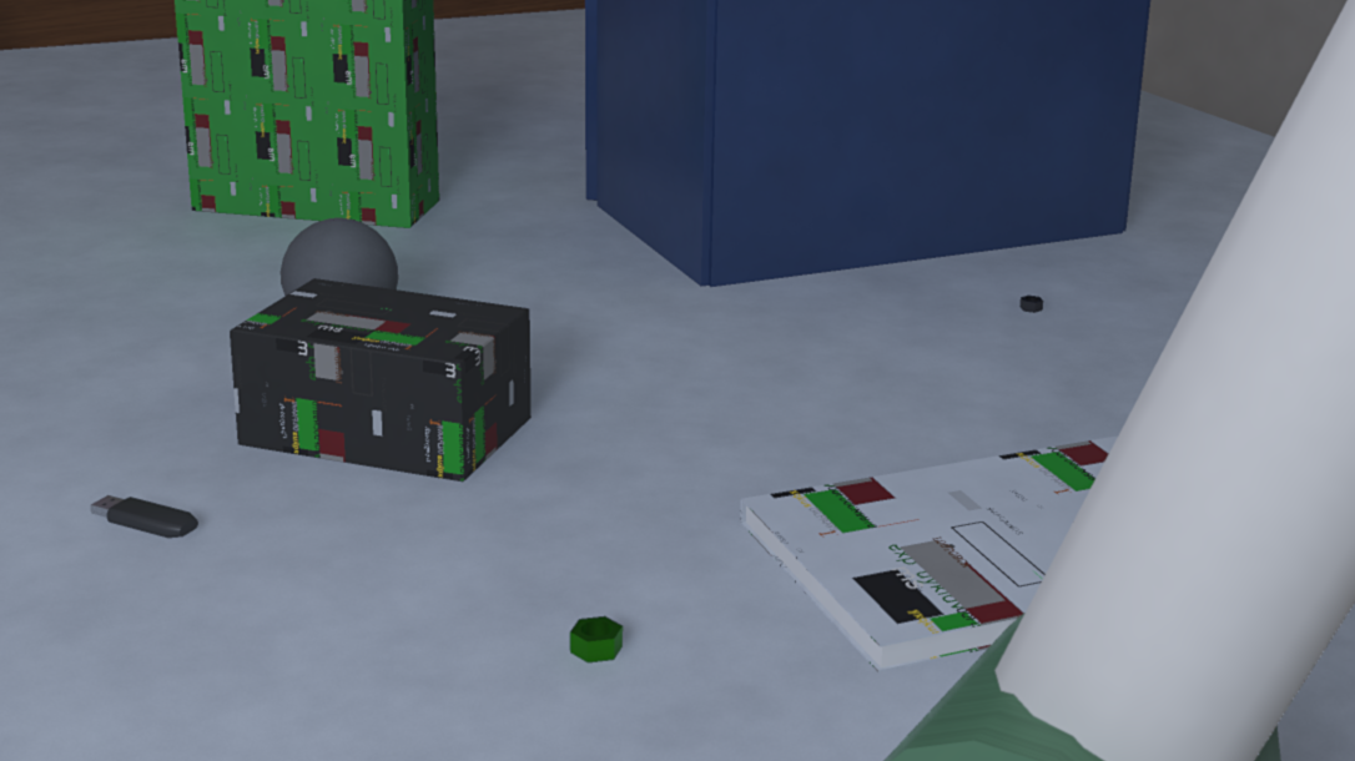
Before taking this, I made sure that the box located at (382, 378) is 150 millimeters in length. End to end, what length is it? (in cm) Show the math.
Physical size = 15.0 cm (as stated)
So the length is 15.0 cm.
